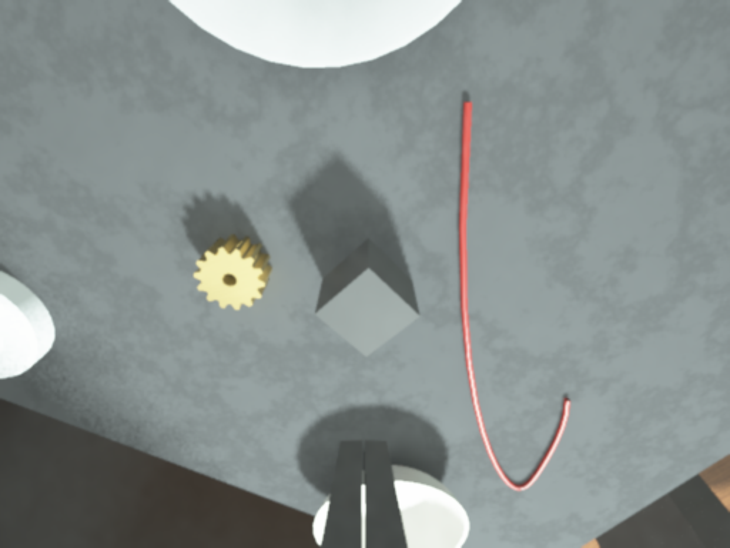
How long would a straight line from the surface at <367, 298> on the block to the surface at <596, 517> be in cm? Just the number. 37.8
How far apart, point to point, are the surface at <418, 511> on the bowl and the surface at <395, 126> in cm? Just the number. 36.4
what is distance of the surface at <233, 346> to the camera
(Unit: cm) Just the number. 30.5
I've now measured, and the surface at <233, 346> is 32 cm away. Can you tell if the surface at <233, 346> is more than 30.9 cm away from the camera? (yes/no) Yes.
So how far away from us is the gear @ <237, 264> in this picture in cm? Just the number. 25.8
